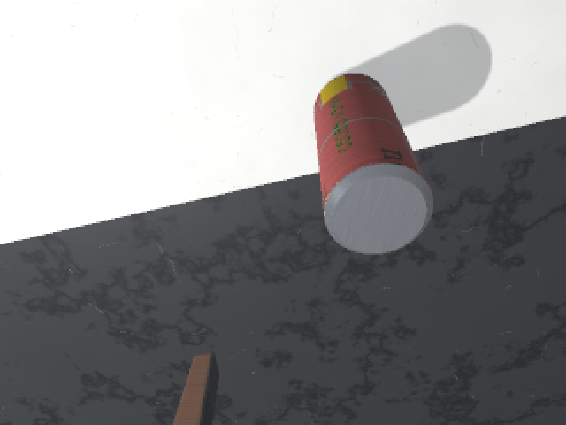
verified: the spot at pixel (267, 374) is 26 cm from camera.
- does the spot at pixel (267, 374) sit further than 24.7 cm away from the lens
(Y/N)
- Y.
